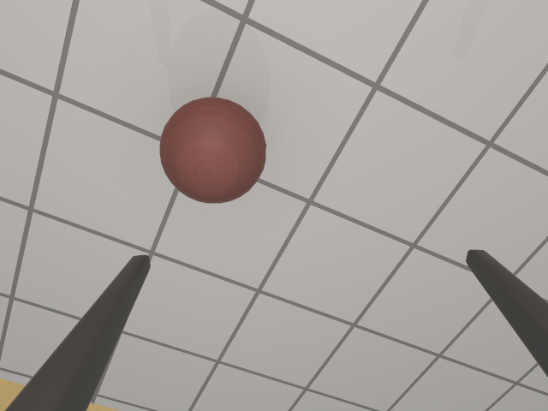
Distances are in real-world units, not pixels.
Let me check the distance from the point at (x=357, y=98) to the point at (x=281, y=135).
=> 0.035 m
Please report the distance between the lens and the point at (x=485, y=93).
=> 0.163 m
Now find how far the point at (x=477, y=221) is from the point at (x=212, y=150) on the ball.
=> 0.134 m
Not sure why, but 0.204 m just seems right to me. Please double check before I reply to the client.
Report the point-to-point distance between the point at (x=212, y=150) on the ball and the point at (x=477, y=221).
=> 0.134 m
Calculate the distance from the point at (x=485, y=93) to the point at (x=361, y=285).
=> 0.106 m
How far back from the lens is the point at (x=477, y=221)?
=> 0.191 m
